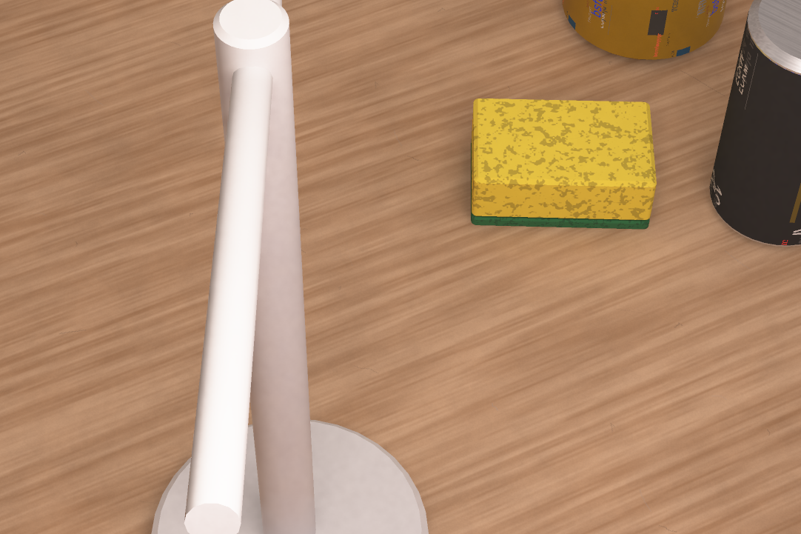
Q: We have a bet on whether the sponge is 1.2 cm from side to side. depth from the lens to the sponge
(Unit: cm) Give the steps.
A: True span ≈ 8.8 cm
Edges: (471, 161), (655, 165)
Apparent span = √((655 − 471)² + (165 − 161)²) = 184 px
Focal length ≈ 1750 px
Distance from the camera = focal length × true span / apparent span = 1750 × 8.8 / 184 = 83.7 cm
